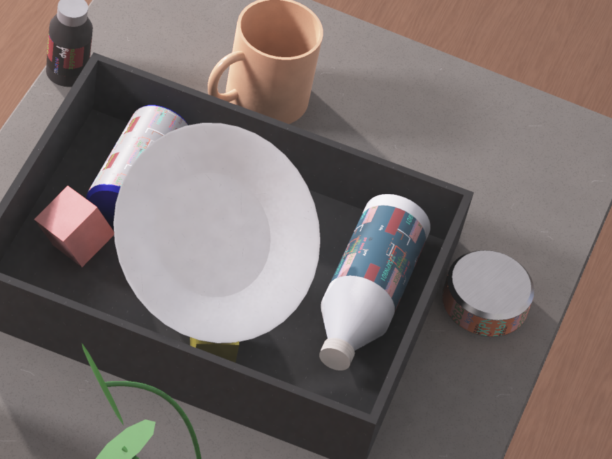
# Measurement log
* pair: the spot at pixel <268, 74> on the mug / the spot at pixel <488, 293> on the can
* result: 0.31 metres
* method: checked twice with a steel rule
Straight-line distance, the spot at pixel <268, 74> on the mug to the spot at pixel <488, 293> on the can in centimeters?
31 centimetres

